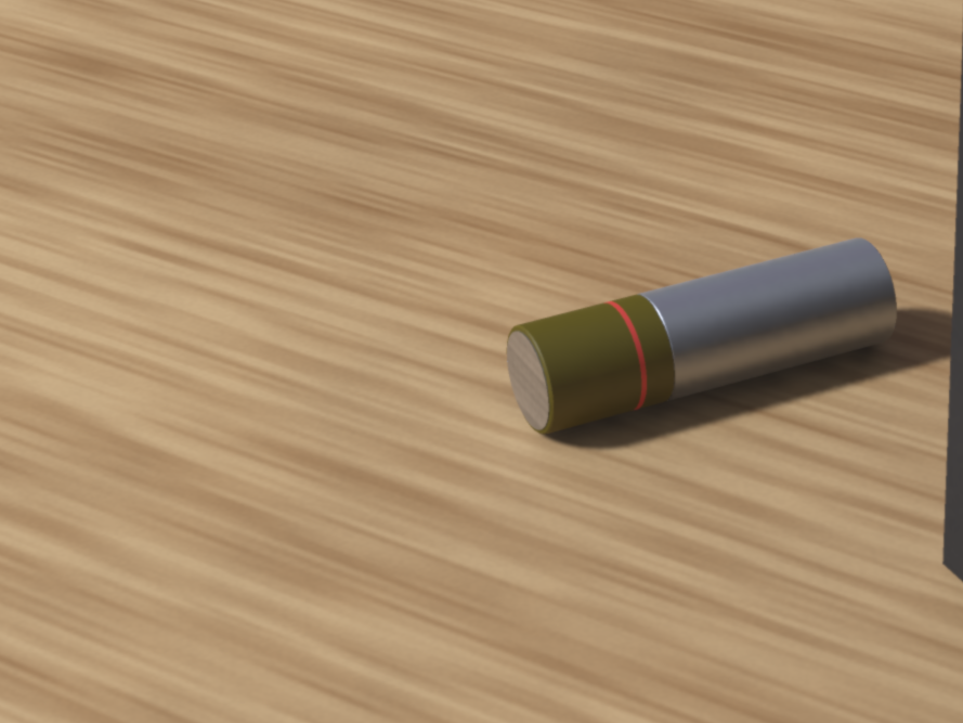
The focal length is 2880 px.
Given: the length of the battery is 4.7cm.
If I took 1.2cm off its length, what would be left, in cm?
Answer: 3.5cm
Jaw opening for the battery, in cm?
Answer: approximately 1.3cm
